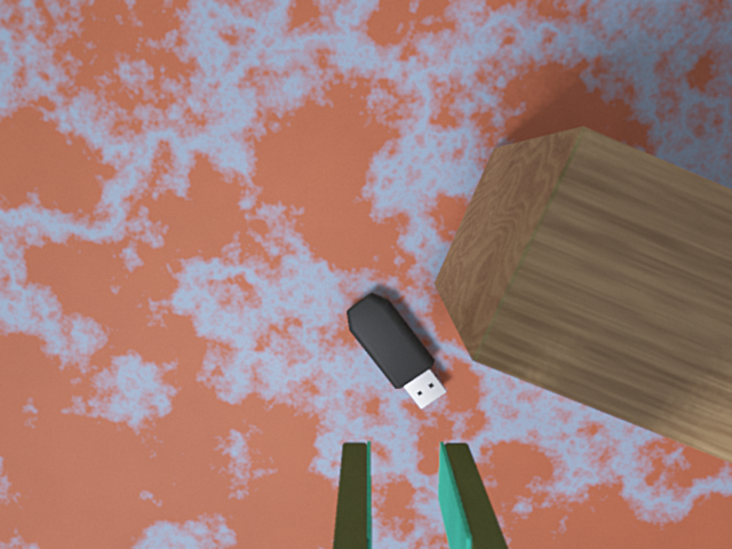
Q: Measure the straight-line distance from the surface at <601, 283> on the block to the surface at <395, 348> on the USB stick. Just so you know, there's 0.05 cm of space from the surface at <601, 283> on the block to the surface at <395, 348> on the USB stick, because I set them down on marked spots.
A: 0.05 cm can't be right. It looks like about 9 cm.
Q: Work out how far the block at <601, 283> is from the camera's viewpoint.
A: Its depth is about 10.1 cm.
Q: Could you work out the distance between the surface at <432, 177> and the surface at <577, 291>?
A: Around 8.5 cm, point to point.
